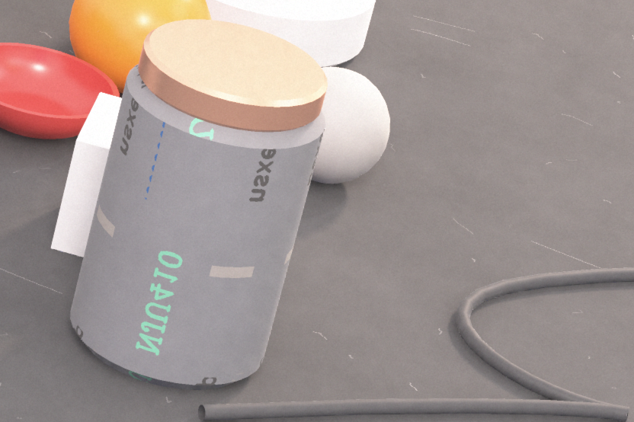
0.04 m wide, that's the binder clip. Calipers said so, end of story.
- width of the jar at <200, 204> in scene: 0.09 m
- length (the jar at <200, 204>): 0.16 m
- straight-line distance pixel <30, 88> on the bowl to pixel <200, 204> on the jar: 0.29 m
